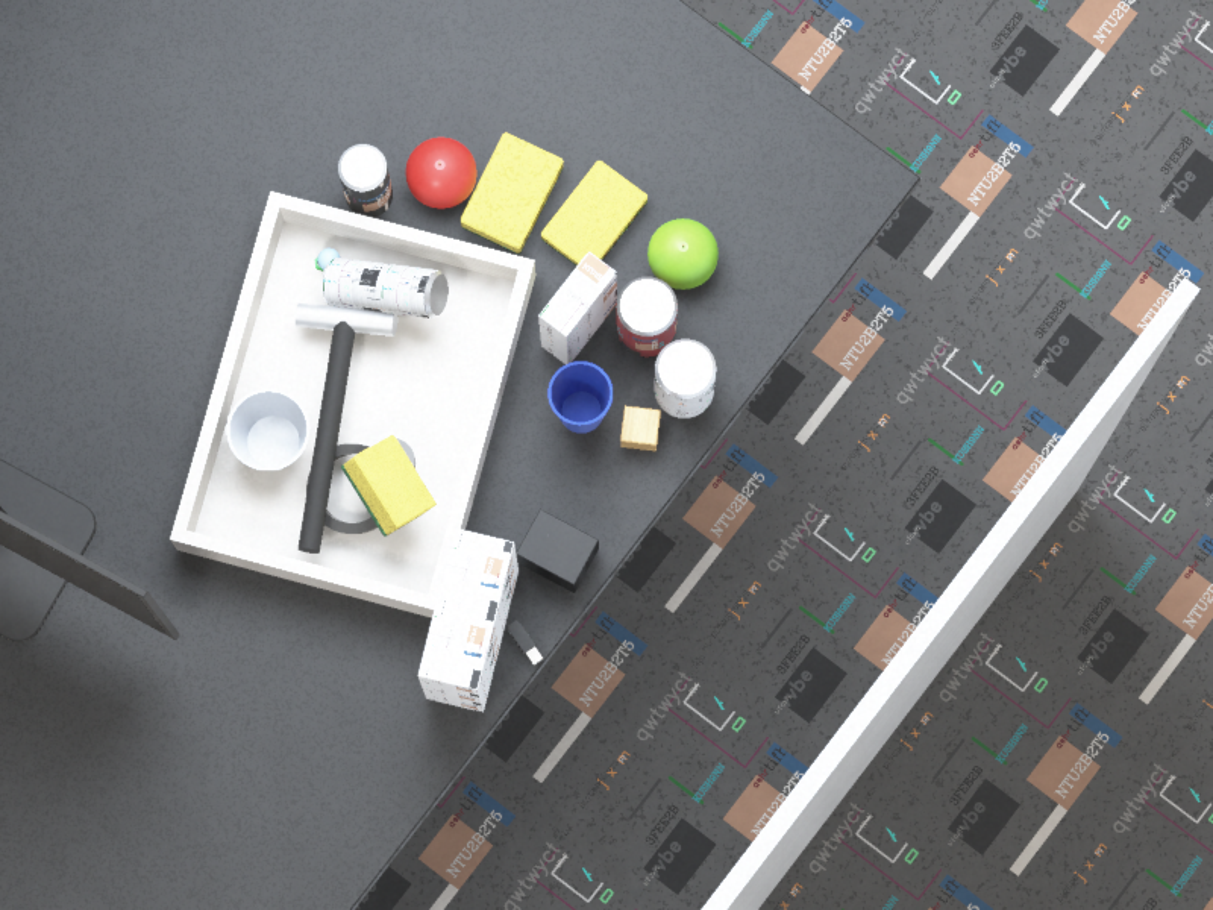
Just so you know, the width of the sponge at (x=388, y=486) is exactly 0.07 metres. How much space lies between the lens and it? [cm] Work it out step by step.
Real size ≈ 7.0 cm (from the question)
Opposite edges: (363, 501), (414, 469)
Size in pixels = sqrt((414 - 363)^2 + (501 - 469)^2) = 60 px
Focal length ≈ 4380 px
Depth = focal length * real size / size in pixels = 4380 * 7.0 / 60 = 511.0 cm
